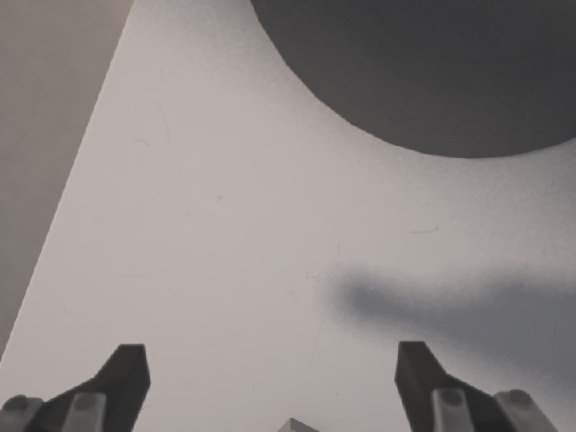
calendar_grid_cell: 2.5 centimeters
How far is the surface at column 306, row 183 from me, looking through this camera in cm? 20.1 cm
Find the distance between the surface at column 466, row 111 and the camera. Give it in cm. 17.6 cm
